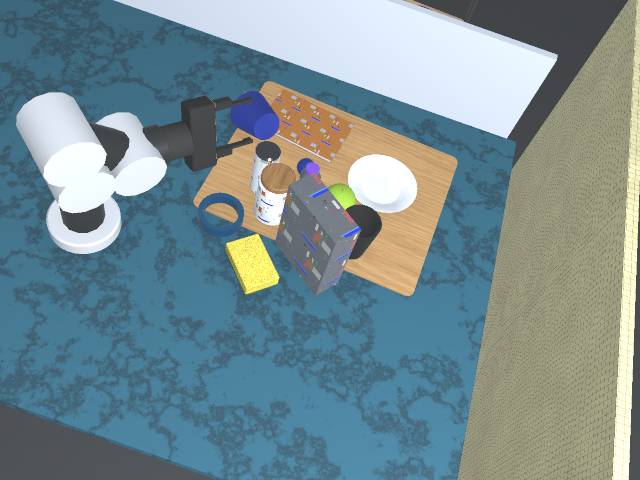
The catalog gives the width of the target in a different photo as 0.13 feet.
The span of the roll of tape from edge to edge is 0.3 feet.
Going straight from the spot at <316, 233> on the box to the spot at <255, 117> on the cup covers 1 foot.
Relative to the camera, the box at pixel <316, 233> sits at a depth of 4.3 feet.
